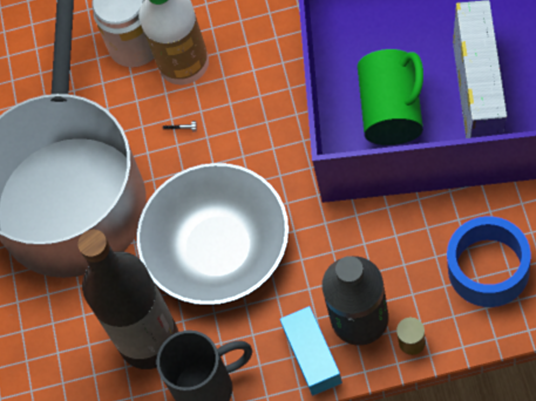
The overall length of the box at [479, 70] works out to 0.17 meters.
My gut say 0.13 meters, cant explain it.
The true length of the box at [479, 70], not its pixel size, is 0.17 meters.
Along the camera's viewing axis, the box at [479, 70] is 1.85 meters out.
